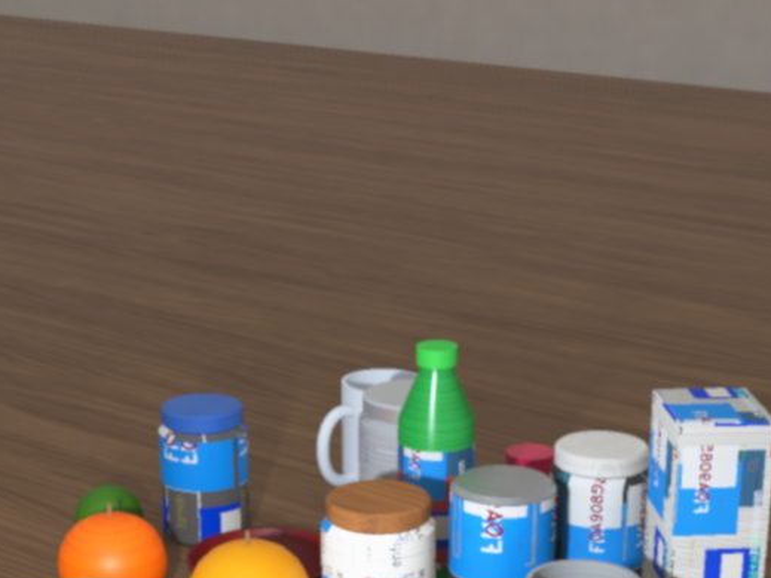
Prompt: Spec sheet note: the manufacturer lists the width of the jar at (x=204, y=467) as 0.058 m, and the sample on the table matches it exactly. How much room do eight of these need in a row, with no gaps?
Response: It works out to 0.464 m.

